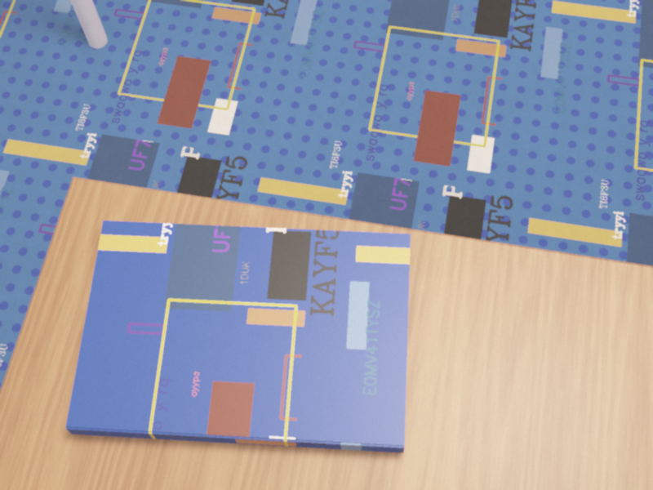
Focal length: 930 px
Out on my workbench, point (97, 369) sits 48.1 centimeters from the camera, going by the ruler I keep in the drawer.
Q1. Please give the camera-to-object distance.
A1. 48.1 centimeters.

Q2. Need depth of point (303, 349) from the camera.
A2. 48.2 centimeters.

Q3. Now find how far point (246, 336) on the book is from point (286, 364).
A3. 2.6 centimeters.

